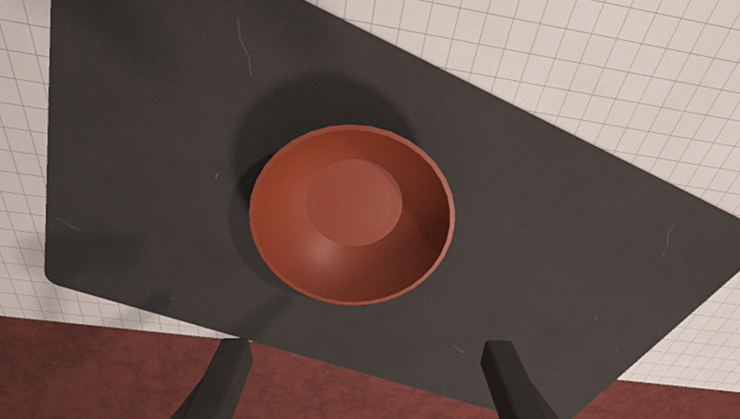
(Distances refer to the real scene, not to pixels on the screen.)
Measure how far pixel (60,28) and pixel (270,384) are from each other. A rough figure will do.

53 inches.

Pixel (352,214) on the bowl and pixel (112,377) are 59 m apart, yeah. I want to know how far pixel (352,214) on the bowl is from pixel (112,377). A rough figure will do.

59 m can't be right. It looks like about 59 inches.

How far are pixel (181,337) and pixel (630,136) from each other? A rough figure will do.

53 inches.

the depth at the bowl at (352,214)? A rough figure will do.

10 inches.

